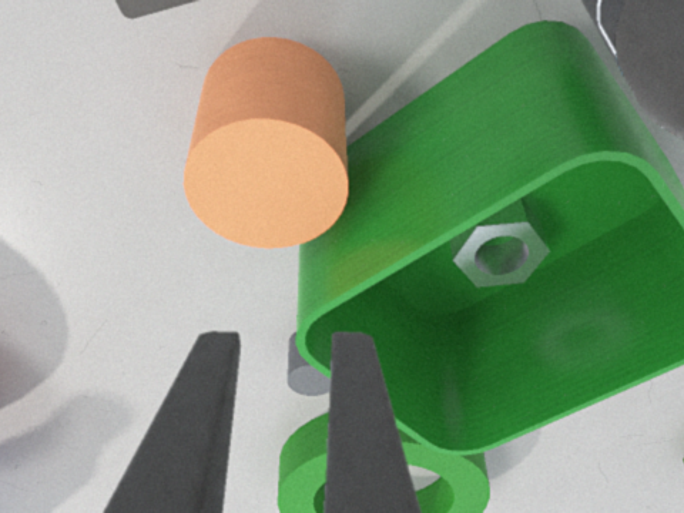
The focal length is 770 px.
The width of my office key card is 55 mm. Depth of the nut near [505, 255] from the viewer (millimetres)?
~308 mm
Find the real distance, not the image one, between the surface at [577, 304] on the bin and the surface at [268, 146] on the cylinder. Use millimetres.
~145 mm
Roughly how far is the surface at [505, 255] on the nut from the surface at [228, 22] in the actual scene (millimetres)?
~140 mm
